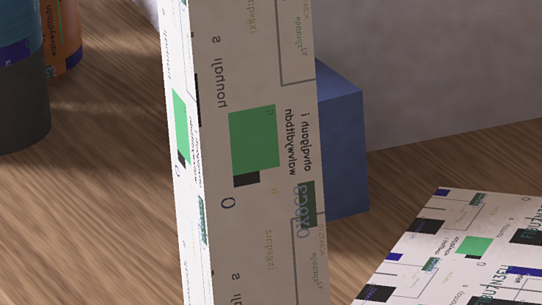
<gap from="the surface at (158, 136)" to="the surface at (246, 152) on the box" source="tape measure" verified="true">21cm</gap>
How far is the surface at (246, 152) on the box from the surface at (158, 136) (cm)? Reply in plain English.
It comes to 21cm.
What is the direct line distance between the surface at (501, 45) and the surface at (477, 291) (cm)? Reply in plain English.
Straight line: 14cm.
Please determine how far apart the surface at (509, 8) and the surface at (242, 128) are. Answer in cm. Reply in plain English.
It comes to 21cm.
